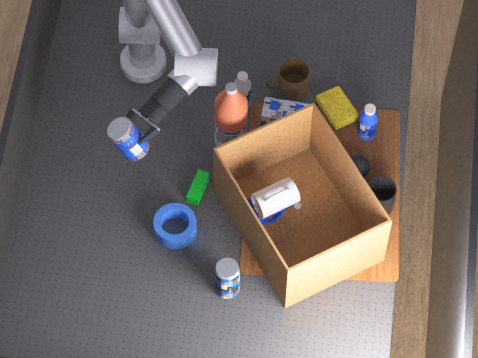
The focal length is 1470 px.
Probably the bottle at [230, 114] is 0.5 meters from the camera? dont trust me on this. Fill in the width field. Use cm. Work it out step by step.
Distance ~ 385.3 cm
Endpoints: (215, 114), (247, 114)
Size in the image = 247 - 215 = 32 px
Physical size = distance * size in the image / focal length = 385.3 * 32 / 1470 = 8.4 cm
